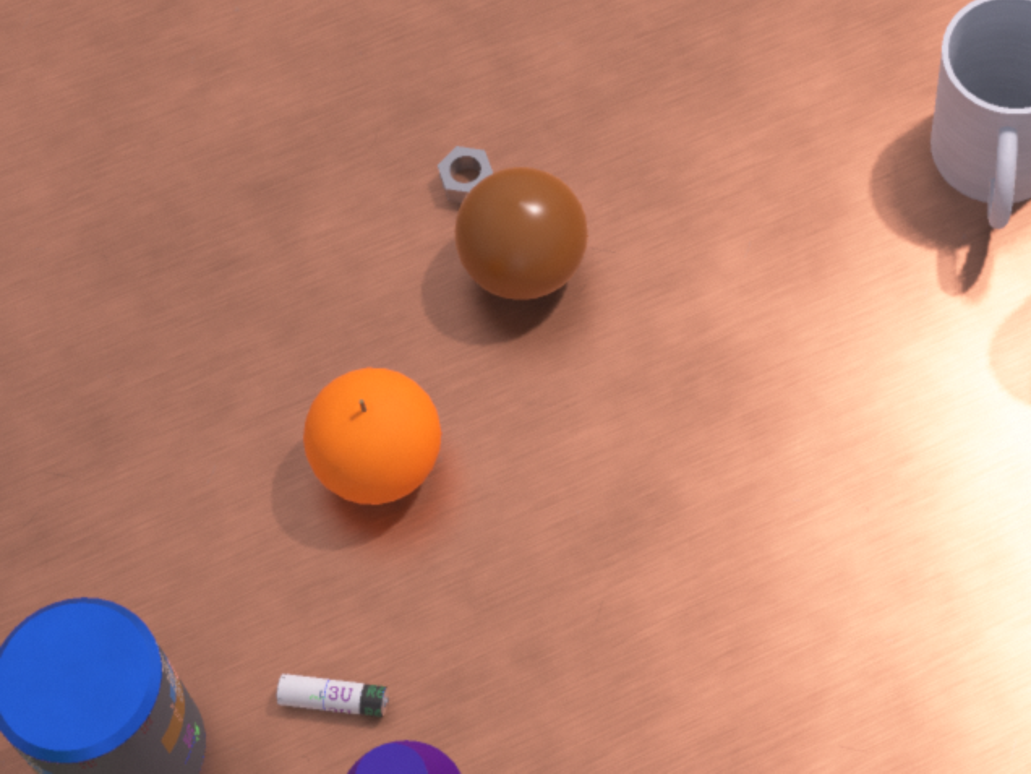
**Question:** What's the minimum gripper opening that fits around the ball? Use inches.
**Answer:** Approximately 2.6in.

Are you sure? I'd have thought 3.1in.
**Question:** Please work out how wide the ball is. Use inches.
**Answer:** It measures about 2.6in.

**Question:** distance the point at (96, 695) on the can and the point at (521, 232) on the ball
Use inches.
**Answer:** I'd say 12in.

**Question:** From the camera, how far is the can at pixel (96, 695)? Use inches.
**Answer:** Looks like 43.4in.

